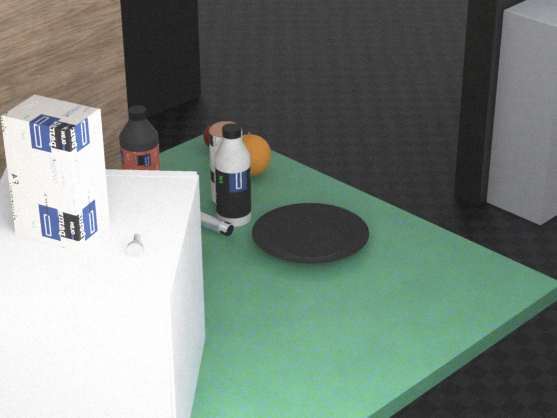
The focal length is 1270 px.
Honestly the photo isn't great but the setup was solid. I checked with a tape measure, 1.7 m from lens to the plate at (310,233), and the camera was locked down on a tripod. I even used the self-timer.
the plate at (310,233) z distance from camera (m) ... 1.7
